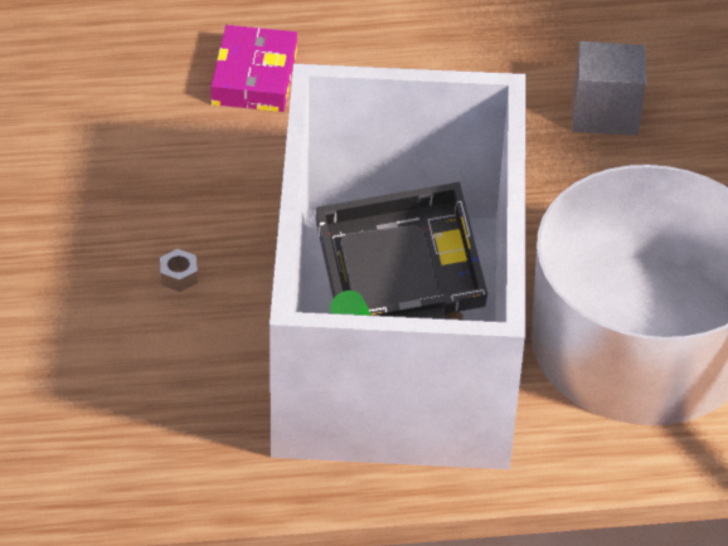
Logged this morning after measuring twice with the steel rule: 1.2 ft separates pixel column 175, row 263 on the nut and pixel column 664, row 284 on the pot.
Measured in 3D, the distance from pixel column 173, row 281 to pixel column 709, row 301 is 1.3 ft.
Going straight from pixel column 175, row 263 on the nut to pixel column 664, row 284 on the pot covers 1.2 ft.
